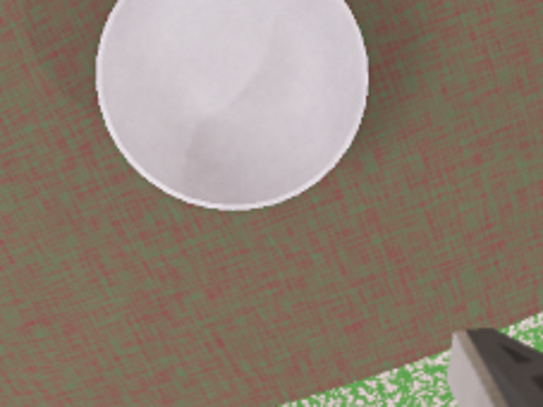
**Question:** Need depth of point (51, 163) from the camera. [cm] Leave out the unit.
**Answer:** 37.9

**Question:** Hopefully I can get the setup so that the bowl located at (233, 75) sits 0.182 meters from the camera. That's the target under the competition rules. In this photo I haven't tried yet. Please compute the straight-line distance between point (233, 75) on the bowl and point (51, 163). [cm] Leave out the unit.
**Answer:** 12.9

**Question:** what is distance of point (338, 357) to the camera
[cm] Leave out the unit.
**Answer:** 42.4

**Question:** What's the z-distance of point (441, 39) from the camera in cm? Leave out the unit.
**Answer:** 34.6

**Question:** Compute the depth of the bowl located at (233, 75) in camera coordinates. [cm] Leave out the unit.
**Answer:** 35.3

